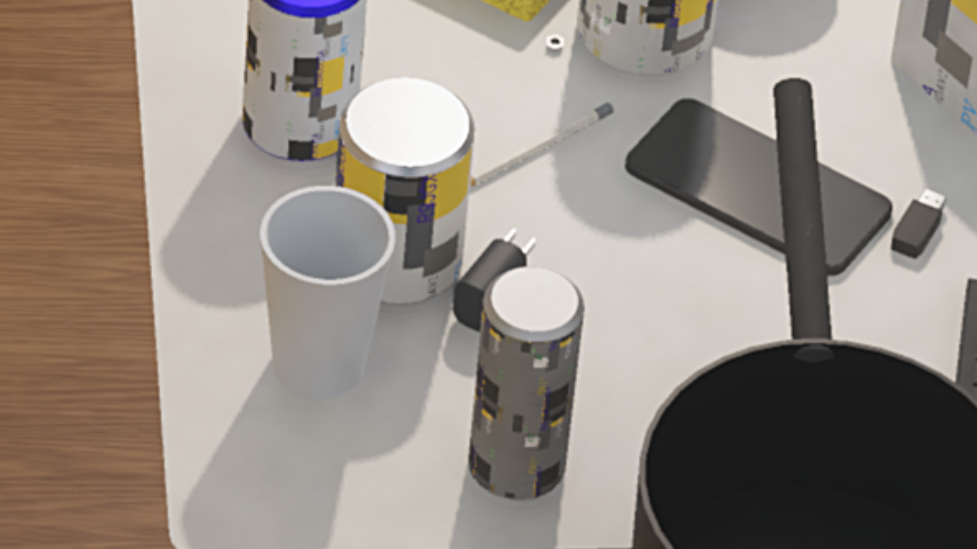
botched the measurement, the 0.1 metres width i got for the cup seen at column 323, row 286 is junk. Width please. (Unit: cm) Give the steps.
Depth ~ 311.7 cm
Endpoints: (266, 292), (381, 292)
Size in pixels = 381 - 266 = 115 px
Focal length ~ 5840 px
Actual size = depth * size in pixels / focal length = 311.7 * 115 / 5840 = 6.1 cm
